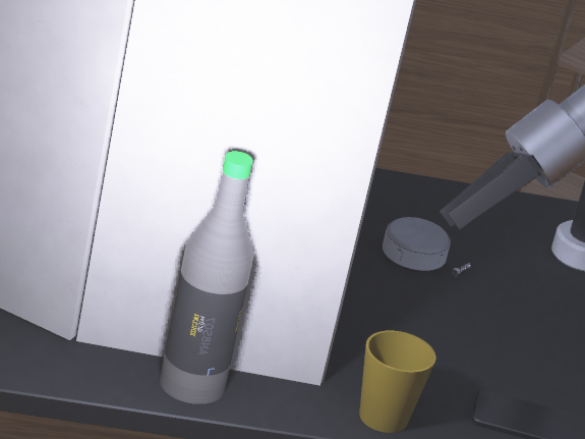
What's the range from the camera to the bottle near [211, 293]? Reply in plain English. The z-distance from the camera to the bottle near [211, 293] is 2.4 meters.
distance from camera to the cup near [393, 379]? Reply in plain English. The z-distance from the camera to the cup near [393, 379] is 2.5 meters.
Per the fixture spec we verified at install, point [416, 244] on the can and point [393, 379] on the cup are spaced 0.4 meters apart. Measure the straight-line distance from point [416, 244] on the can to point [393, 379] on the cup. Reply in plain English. The segment joining point [416, 244] on the can and point [393, 379] on the cup has a length of 0.4 meters.
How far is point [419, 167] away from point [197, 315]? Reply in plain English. The direct distance between point [419, 167] and point [197, 315] works out to 2.2 meters.
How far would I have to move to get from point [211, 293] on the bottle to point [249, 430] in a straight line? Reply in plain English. Between point [211, 293] on the bottle and point [249, 430], the distance is 0.2 meters.
